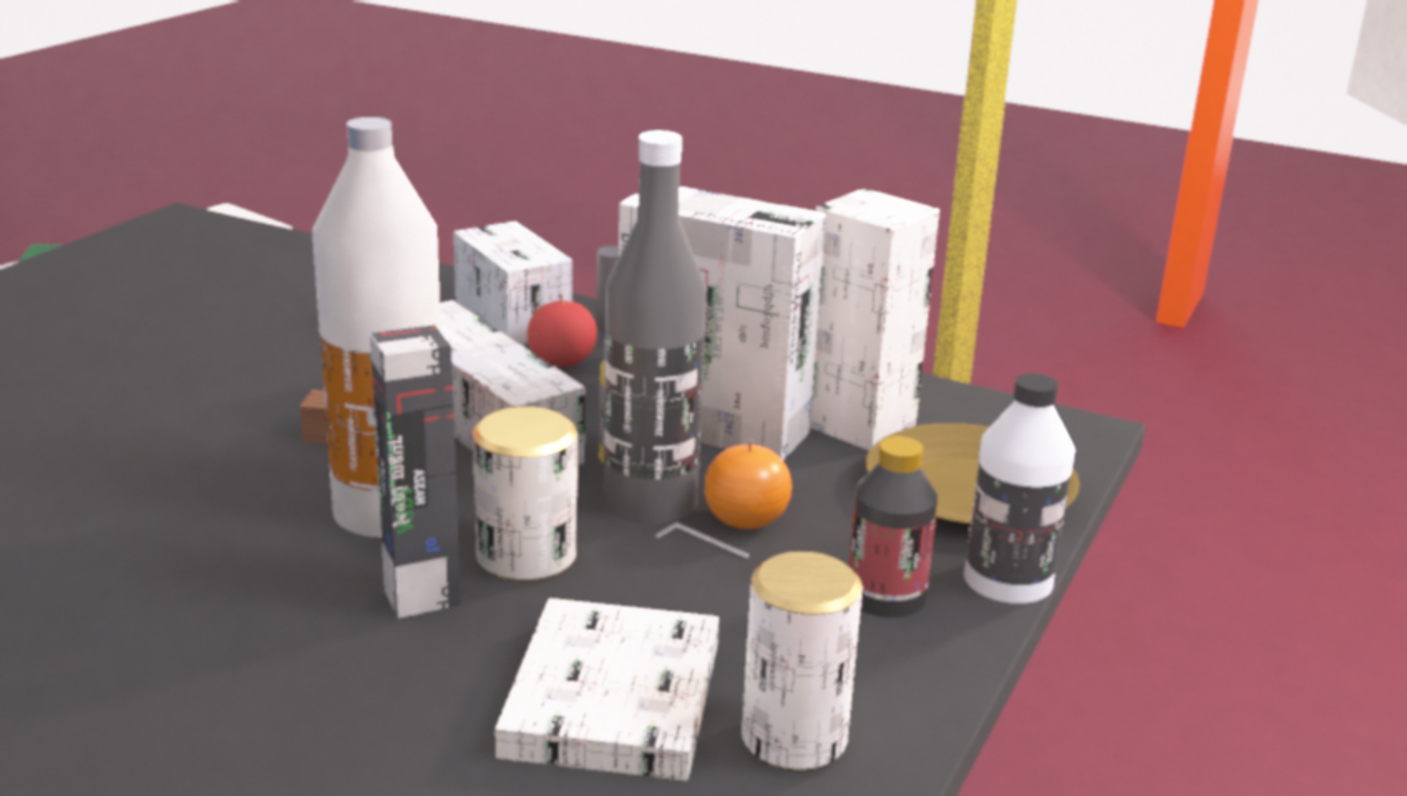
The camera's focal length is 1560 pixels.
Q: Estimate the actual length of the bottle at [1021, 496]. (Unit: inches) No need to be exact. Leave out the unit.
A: 7
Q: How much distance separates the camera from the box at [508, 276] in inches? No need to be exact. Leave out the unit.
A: 58
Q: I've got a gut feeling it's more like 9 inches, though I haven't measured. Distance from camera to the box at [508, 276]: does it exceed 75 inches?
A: no
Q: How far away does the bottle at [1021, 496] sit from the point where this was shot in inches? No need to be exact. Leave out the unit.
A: 43
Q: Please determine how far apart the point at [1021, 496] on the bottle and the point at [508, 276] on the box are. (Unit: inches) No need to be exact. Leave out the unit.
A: 23
